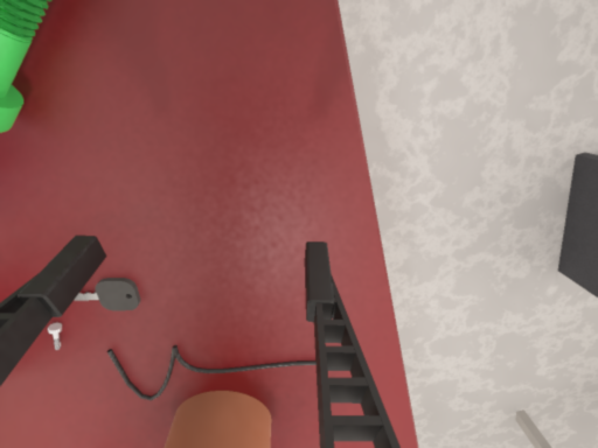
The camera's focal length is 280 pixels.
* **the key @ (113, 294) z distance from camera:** 18.3 cm.
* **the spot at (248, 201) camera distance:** 16.2 cm.
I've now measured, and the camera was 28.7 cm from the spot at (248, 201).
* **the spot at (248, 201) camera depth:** 28.7 cm.
